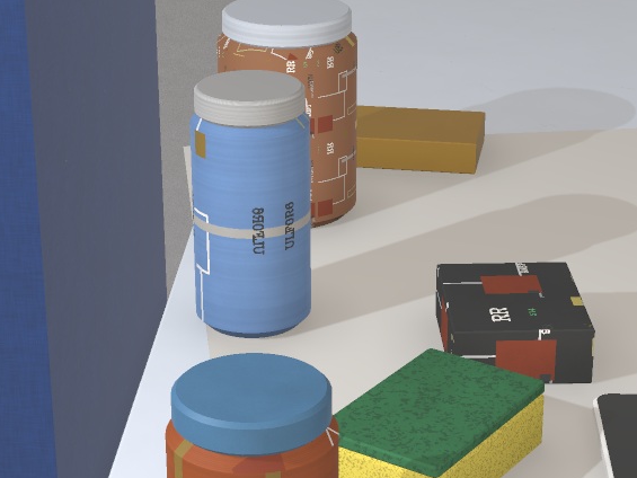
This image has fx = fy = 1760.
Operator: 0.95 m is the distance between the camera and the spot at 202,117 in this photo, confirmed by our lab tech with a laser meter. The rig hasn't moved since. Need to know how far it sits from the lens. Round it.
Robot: 0.95 m
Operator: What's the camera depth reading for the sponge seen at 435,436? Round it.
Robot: 0.81 m
